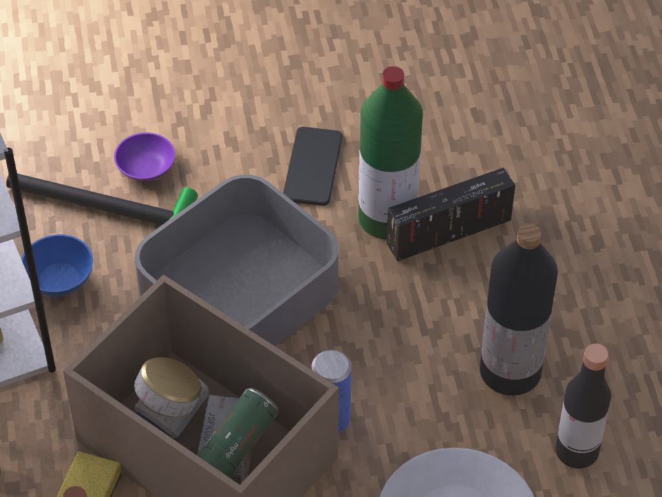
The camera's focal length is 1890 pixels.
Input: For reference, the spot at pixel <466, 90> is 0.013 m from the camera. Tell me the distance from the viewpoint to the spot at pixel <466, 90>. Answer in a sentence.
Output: That 0.013 m doesn't fit this picture. I'd estimate 3 m.
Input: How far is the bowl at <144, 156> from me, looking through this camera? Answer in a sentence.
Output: The bowl at <144, 156> sits about 2.91 m away.
